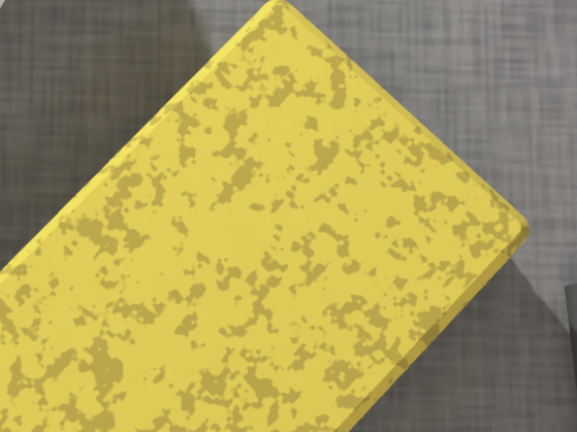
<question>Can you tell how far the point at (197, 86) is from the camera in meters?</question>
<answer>~0.446 m.</answer>
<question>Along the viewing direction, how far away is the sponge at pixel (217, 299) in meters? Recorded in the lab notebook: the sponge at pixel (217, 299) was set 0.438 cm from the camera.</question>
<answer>About 0.438 m, going by the photo. Is 0.438 cm a typo?</answer>
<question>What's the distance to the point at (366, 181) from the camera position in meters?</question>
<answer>~0.445 m.</answer>
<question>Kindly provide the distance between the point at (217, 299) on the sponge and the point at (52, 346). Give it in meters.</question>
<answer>~0.033 m.</answer>
